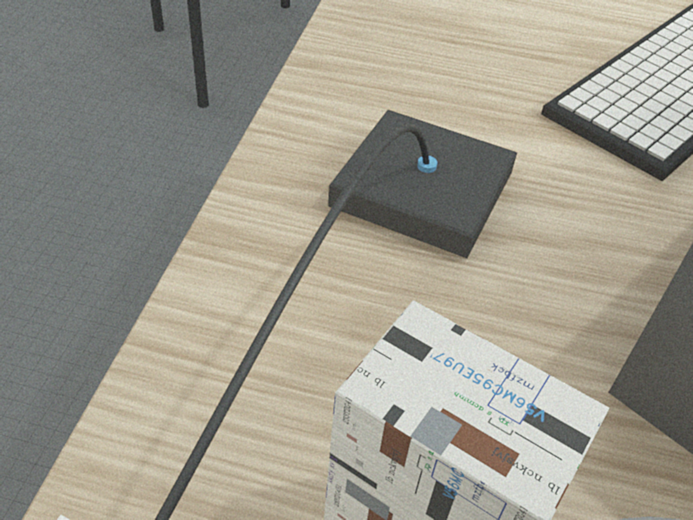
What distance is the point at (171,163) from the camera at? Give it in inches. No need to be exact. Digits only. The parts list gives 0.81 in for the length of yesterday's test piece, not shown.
68

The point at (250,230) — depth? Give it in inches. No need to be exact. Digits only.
23

